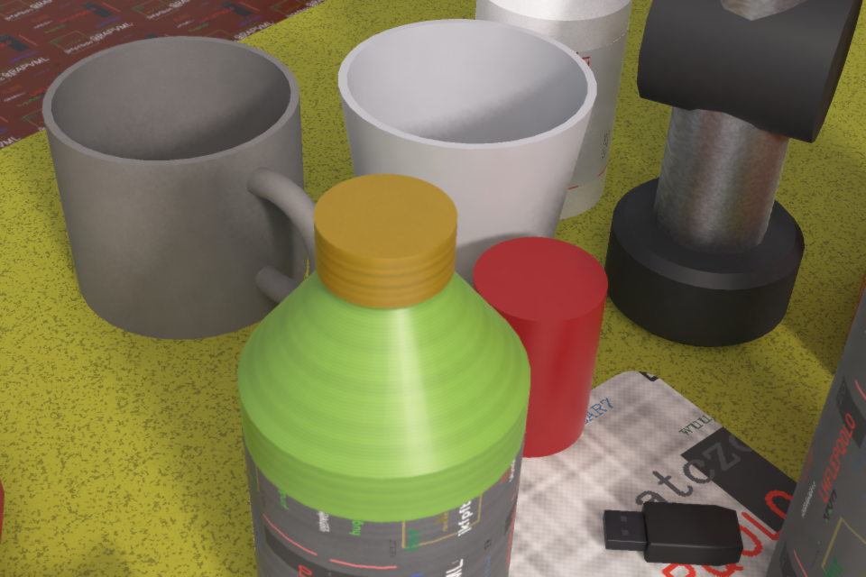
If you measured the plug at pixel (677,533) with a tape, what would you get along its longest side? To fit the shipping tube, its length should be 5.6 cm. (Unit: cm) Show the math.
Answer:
Distance ≈ 35.2 cm
Endpoints: (604, 529), (741, 536)
Size in pixels = √((741 − 604)² + (536 − 529)²) = 137 px
Focal length ≈ 1170 px
Real size = distance × size in pixels / focal length = 35.2 × 137 / 1170 = 4.1 cm
